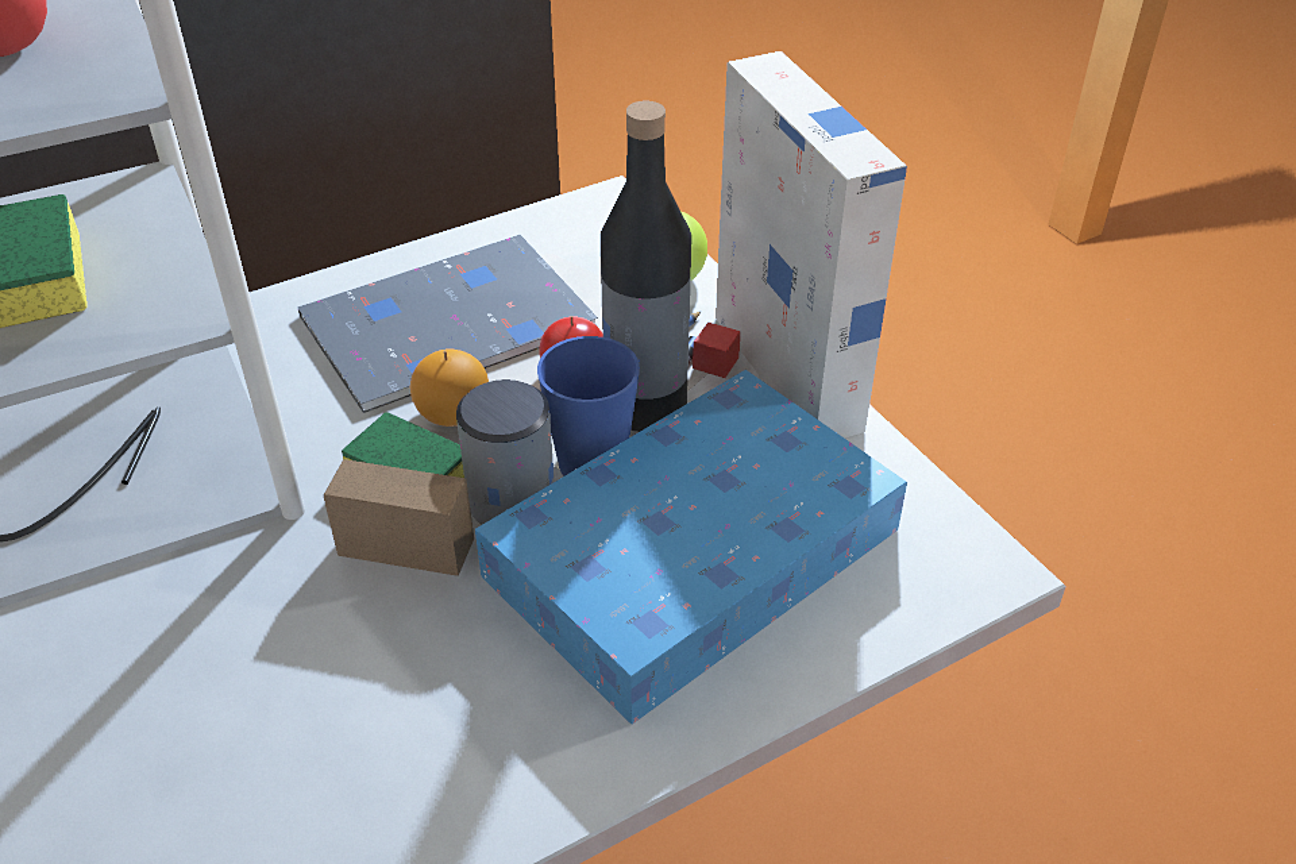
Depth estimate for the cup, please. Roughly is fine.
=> about 1.11 meters
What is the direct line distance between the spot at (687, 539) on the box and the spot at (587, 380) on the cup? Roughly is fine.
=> about 0.2 meters
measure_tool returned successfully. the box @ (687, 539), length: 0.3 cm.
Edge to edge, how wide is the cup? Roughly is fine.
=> about 0.07 meters
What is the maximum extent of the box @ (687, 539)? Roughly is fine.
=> I think there's been a mix-up: it looks like 0.3 meters, not 0.3 cm.
